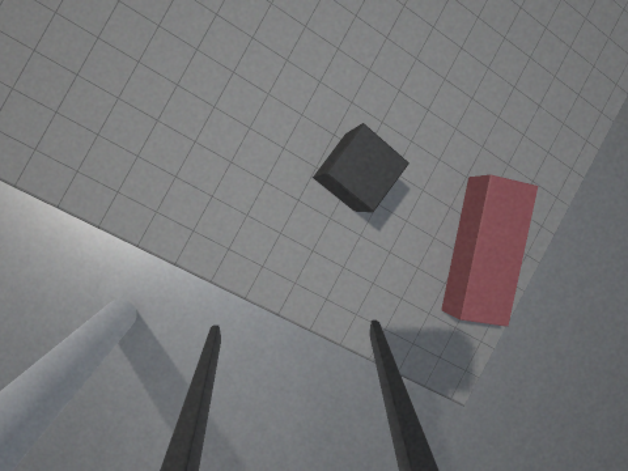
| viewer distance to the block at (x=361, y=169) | 201 millimetres. |
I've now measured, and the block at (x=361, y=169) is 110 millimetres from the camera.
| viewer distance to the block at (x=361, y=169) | 110 millimetres. |
